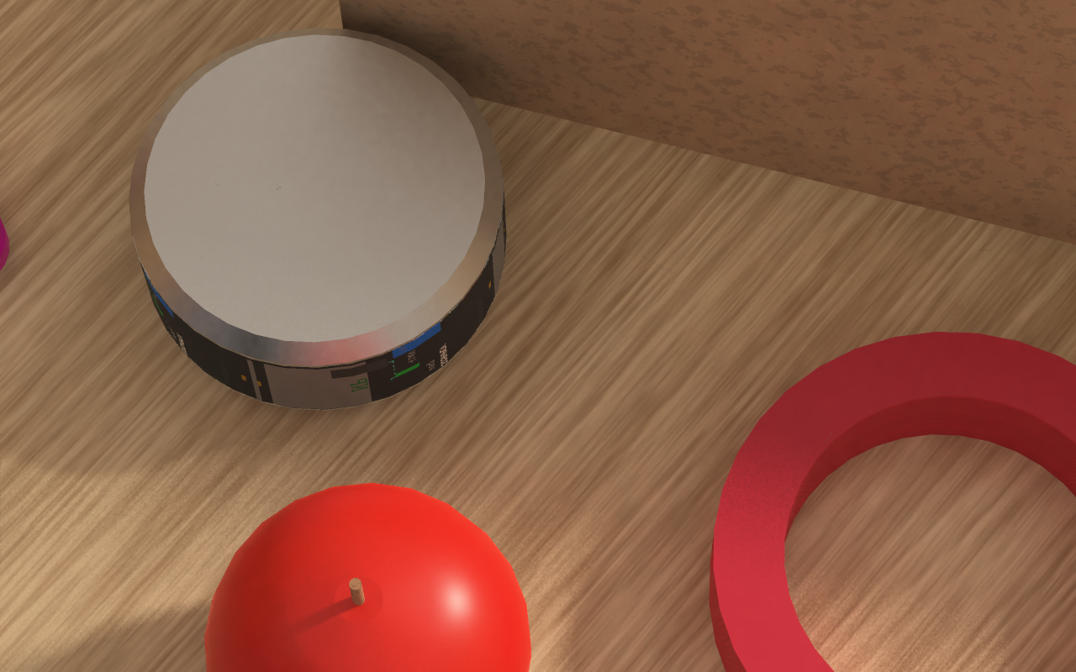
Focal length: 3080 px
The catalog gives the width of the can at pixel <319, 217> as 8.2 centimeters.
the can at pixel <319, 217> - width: 8.2 centimeters
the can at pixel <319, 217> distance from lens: 67.7 centimeters
